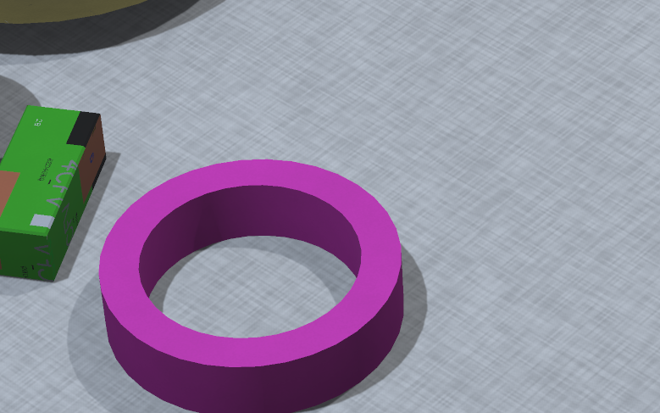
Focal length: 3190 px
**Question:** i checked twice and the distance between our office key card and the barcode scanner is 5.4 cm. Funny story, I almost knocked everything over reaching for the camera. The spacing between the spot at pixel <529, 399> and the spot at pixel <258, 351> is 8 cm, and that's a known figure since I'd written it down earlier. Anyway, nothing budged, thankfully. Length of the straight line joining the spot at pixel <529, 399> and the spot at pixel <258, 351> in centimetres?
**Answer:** 8cm

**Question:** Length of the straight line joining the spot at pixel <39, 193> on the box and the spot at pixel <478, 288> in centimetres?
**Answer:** approx. 13.6cm

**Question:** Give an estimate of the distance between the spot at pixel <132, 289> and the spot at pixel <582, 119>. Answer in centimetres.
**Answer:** approx. 16.6cm

